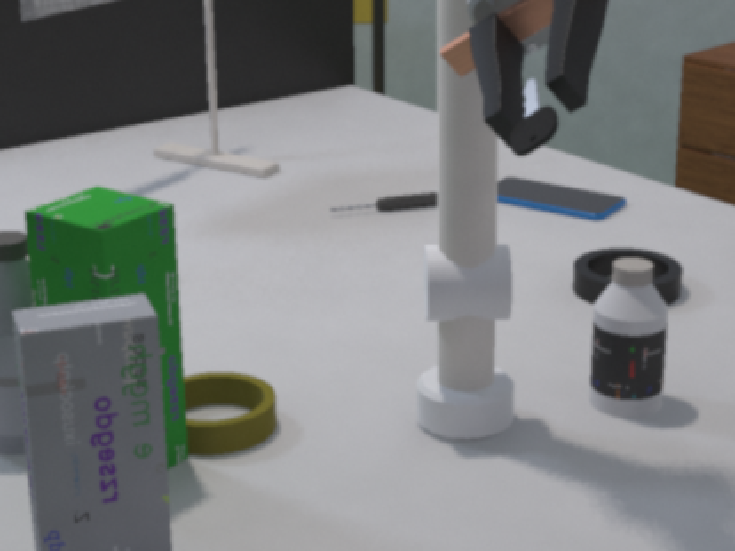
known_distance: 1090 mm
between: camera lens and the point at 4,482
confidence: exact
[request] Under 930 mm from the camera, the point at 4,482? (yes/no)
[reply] No.
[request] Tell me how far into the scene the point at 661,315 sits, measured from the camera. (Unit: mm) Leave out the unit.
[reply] 1147
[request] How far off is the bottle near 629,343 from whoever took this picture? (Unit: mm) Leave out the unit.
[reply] 1145
